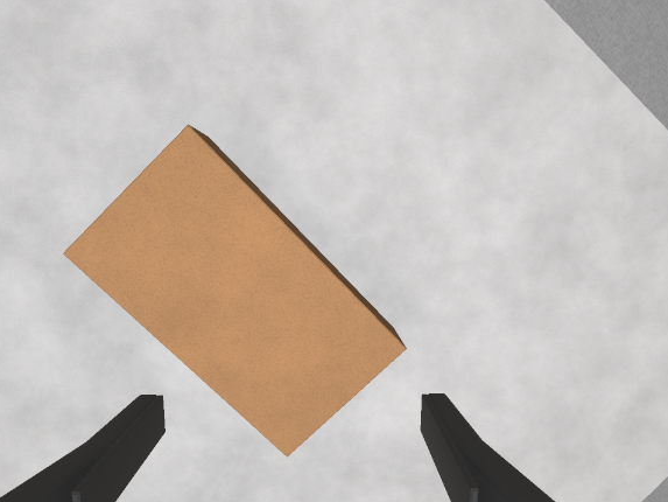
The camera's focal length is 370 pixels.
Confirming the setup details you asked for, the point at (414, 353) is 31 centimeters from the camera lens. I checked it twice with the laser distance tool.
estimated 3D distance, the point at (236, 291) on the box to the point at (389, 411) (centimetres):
17
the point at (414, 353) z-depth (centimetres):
31
